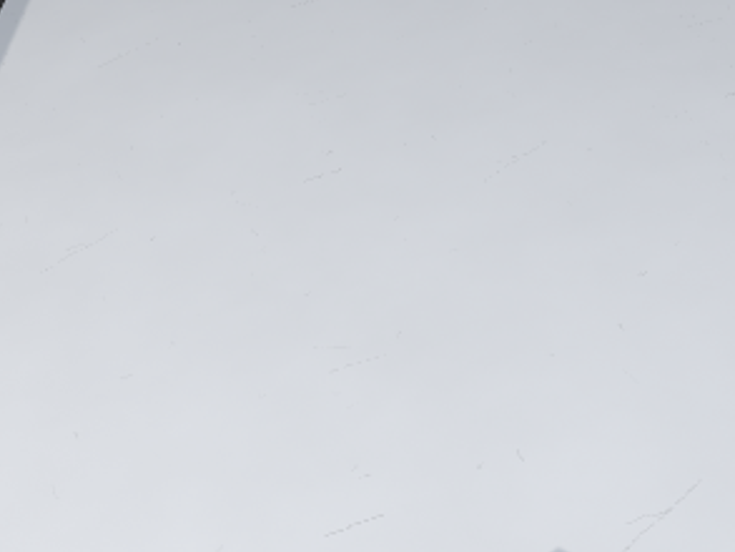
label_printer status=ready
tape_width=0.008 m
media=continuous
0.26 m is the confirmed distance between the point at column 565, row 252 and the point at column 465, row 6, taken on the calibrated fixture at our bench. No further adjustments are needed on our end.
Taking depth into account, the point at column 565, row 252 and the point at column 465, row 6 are 0.26 m apart.
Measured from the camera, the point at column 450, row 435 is 0.36 m away.
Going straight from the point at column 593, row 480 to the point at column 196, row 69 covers 0.401 m.
